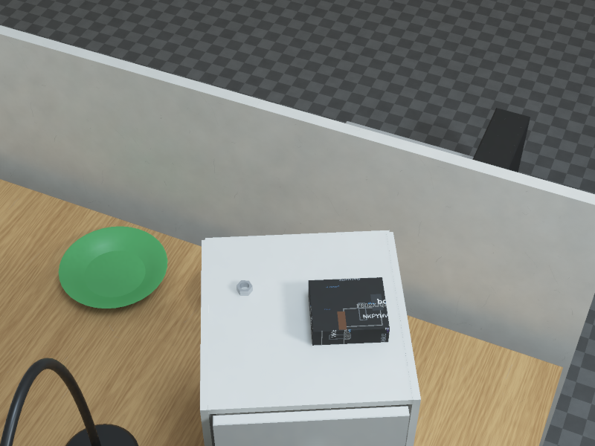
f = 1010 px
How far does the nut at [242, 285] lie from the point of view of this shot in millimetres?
~1151 millimeters.
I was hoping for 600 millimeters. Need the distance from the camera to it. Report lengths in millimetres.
~1151 millimeters.
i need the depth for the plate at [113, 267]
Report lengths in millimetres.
~1701 millimeters.
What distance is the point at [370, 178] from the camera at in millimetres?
~1518 millimeters.
